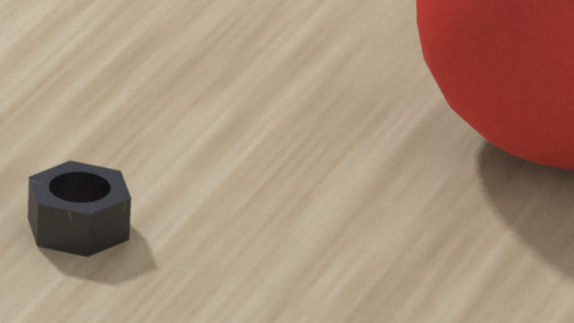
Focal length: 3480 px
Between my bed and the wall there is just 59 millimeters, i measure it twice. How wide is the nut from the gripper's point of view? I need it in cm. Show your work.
Depth: about 70.7 cm
Opposite edges: (28, 206), (130, 211)
Span in pixels = sqrt((130 - 28)^2 + (211 - 206)^2) = 102 px
Actual span = depth * span in pixels / focal length = 70.7 * 102 / 3480 = 2.1 cm
